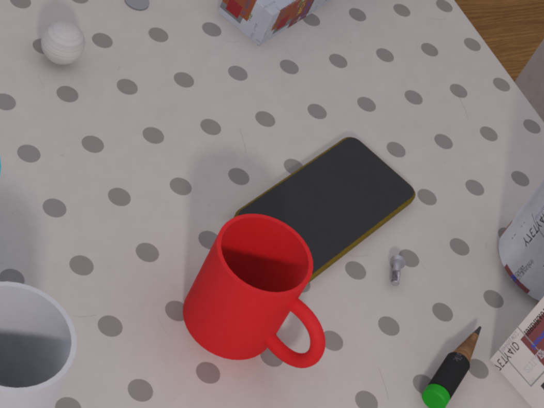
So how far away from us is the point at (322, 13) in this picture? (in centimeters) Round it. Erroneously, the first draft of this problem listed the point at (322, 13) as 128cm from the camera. 115cm
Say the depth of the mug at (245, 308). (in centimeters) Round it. 83cm
